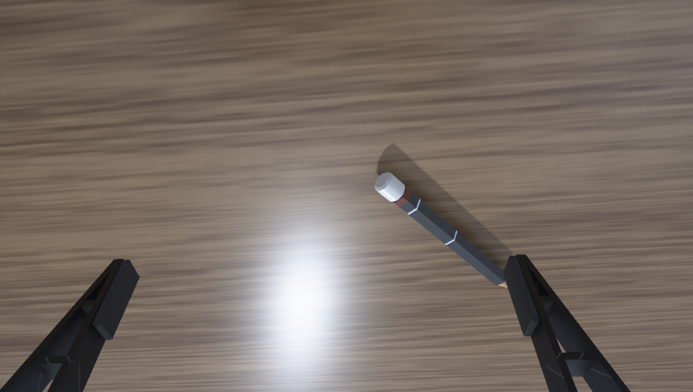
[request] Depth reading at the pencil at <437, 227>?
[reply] 0.187 m
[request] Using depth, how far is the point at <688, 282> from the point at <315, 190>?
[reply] 0.209 m
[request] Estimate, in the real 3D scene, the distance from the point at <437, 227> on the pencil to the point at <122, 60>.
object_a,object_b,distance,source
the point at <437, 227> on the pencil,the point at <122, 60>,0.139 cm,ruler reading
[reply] Roughly 0.139 m. The 0.139 cm figure must have the wrong number or unit.
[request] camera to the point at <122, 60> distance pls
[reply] 0.144 m
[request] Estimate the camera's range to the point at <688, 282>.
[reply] 0.228 m
